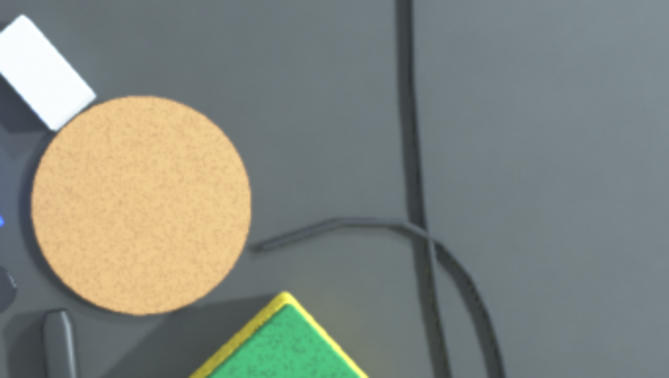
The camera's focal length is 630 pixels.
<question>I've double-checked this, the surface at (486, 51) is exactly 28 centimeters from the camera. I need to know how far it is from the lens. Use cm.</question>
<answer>28 centimeters.</answer>
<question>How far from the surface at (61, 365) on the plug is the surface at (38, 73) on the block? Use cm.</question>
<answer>Approx. 11.7 centimeters.</answer>
